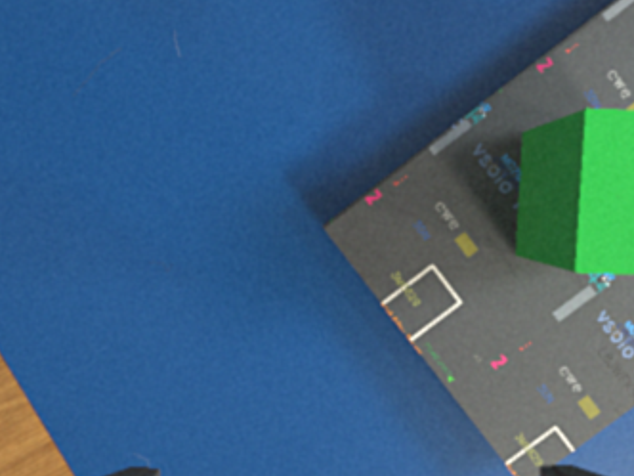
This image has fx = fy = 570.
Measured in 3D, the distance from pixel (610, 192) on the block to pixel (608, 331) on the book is 7.3 cm.
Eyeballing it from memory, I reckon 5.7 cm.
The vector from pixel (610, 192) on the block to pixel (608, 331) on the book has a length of 7.3 cm.
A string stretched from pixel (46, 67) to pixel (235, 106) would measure 7.1 cm.
